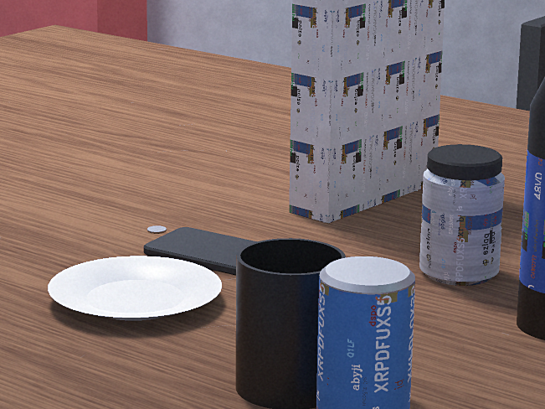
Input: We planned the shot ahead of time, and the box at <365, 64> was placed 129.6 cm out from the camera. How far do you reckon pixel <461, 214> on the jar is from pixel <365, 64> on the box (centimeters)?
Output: Pixel <461, 214> on the jar and pixel <365, 64> on the box are 19.3 cm apart.
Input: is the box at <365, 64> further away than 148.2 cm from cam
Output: no
